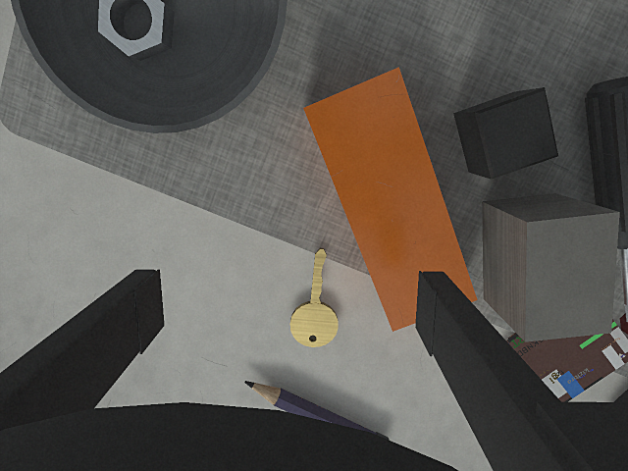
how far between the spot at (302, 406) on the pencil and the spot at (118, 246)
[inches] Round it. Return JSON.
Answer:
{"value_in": 5}
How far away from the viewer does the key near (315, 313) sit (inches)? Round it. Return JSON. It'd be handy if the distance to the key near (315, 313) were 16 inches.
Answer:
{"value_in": 9}
